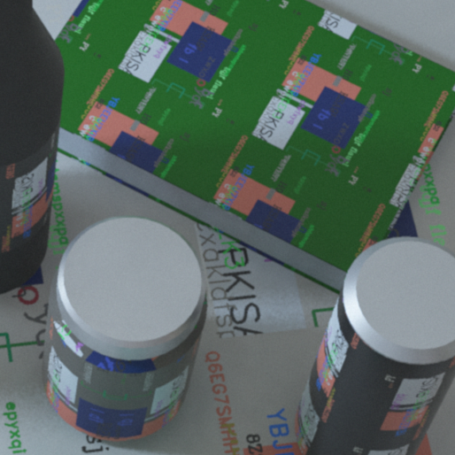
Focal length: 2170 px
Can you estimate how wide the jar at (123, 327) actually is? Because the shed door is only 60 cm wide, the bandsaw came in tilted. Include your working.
Depth ≈ 86.0 cm
Edges: (47, 318), (200, 337)
Size in pixels = √((200 − 47)² + (337 − 318)²) = 154 px
Real size = depth × size in pixels / focal length = 86.0 × 154 / 2170 = 6.1 cm
